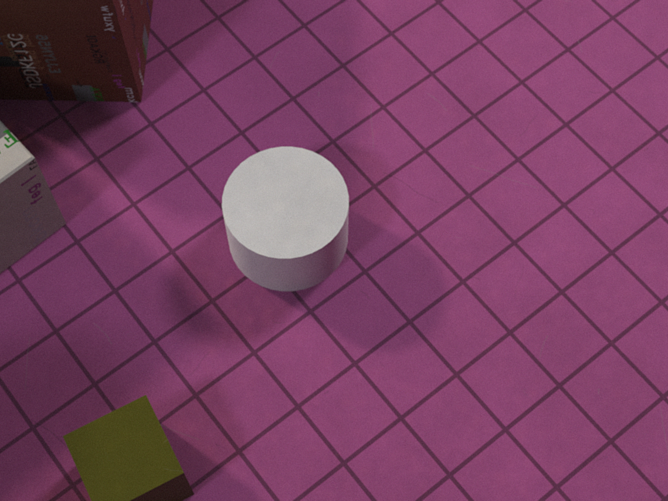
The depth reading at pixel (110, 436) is 36.3 centimeters.
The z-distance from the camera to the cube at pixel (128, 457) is 36 centimeters.
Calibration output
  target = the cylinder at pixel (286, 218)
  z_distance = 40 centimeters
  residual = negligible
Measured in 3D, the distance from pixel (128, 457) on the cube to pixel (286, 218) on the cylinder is 10.2 centimeters.
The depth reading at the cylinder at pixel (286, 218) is 40 centimeters.
